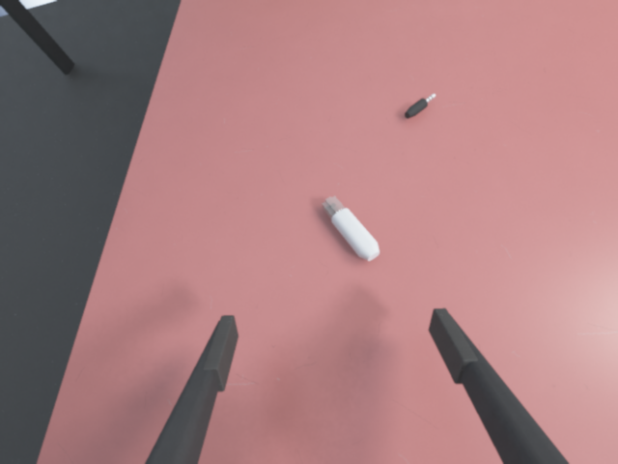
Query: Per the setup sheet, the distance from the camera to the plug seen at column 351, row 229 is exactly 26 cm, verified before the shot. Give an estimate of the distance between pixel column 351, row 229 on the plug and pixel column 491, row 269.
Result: 12.3 cm
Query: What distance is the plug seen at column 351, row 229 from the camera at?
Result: 26 cm
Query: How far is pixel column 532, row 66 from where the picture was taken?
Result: 35.2 cm
